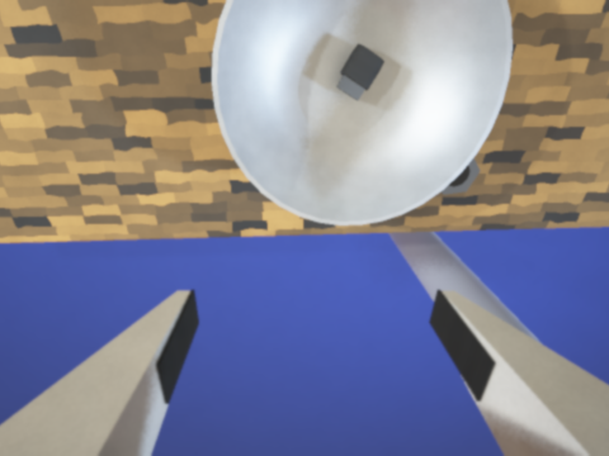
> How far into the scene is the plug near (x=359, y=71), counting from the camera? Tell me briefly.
Estimated at 20.7 centimeters.
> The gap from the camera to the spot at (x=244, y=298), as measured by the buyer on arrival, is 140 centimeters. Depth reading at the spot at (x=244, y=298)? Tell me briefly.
No need to estimate: it's 140 centimeters.
